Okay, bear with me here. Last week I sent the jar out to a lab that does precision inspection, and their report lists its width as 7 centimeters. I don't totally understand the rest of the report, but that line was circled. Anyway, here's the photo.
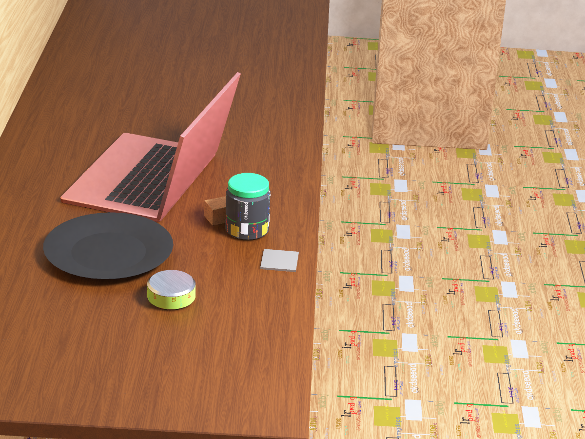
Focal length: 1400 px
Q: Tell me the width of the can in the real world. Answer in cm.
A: 7 centimeters.
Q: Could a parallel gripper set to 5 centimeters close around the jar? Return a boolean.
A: False
